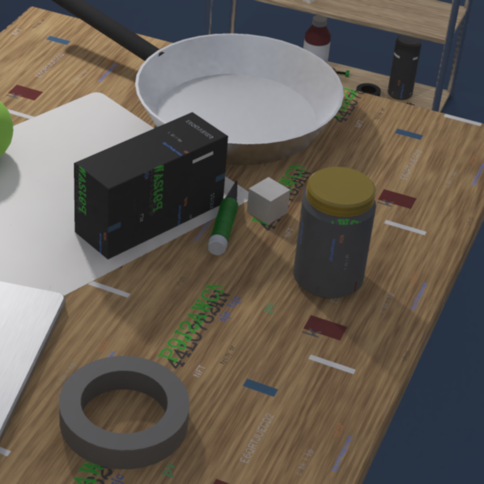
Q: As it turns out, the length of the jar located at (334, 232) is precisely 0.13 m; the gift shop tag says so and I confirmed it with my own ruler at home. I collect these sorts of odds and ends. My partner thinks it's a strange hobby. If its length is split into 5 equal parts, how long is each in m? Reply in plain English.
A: That would be 0.026 m.
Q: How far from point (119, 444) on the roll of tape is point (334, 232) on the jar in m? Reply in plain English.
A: Straight line: 0.302 m.
